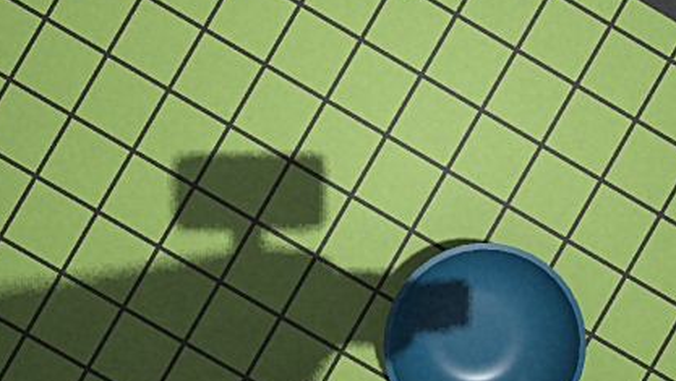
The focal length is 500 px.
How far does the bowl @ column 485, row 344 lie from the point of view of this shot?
267mm.

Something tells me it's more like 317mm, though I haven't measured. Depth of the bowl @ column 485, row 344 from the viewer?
267mm.

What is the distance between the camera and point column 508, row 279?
262mm.

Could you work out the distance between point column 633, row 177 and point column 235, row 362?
236mm.

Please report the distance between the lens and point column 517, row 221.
266mm.

